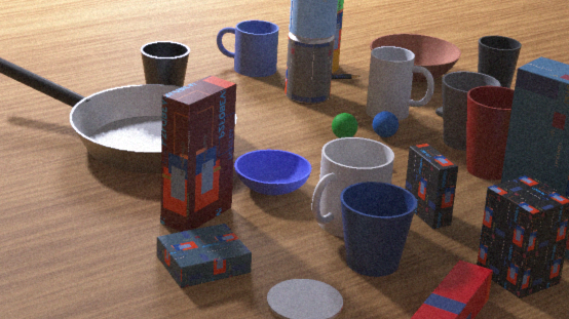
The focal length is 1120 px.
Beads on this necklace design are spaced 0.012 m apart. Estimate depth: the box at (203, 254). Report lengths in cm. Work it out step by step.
True size ~ 9.9 cm
Endpoints: (163, 263), (245, 247)
Apparent size = sqrt((245 - 163)**2 + (263 - 247)**2) = 84 px
Depth = focal length * true size / apparent size = 1120 * 9.9 / 84 = 132.0 cm
